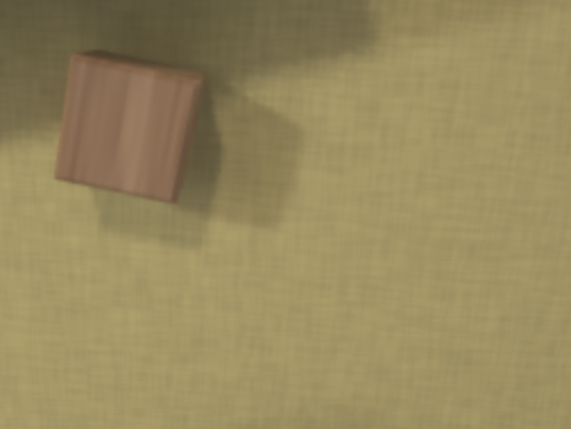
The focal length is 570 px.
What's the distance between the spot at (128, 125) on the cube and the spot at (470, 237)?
The distance is about 0.108 m.

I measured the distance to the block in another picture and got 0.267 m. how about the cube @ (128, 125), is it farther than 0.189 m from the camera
no

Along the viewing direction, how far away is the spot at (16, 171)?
0.162 m, roughly.

